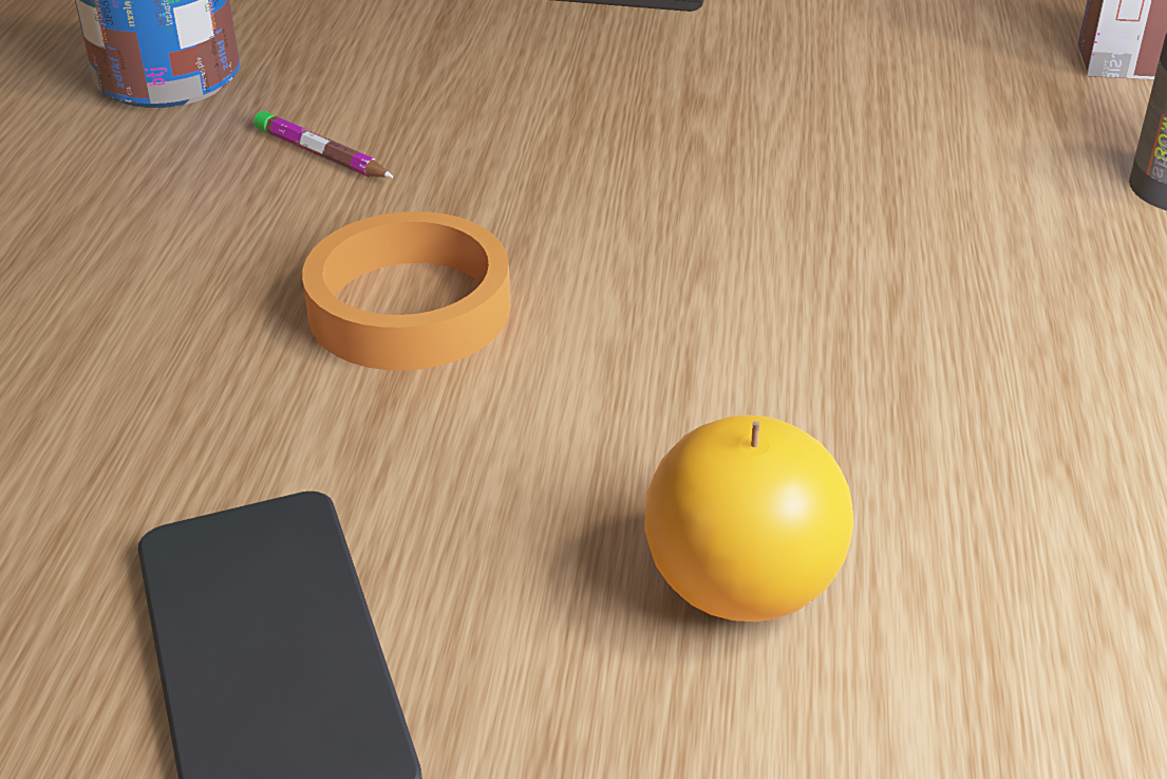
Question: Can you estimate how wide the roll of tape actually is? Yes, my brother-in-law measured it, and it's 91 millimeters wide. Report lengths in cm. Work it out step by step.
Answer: Physical span = 9.1 cm (your figure)
No estimate is needed, so the answer is 9.1 cm.
